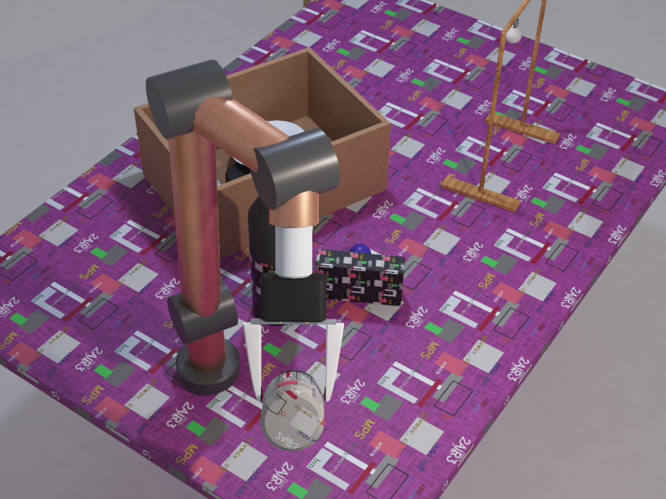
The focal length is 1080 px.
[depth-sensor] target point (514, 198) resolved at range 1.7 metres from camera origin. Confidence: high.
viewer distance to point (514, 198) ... 1.7 metres.
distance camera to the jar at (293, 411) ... 1.08 metres.
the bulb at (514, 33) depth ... 1.54 metres.
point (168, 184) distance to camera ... 1.64 metres.
